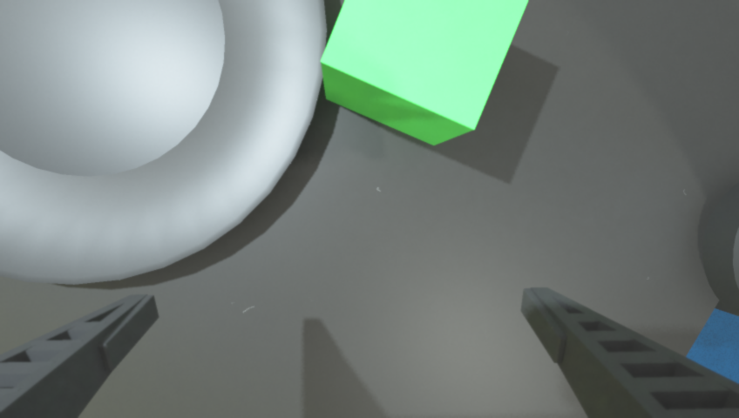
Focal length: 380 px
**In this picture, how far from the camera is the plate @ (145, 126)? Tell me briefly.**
About 0.186 meters.

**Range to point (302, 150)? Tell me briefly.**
0.197 meters.

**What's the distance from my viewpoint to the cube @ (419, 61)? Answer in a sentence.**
The camera is 0.139 meters from the cube @ (419, 61).

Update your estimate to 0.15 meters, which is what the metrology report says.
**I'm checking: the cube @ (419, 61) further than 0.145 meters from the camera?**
yes

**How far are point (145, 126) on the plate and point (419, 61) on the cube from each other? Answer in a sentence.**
It comes to 0.148 meters.

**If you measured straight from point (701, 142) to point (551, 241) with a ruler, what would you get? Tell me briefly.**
0.11 meters

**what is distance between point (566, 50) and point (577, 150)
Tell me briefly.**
Straight line: 0.058 meters.

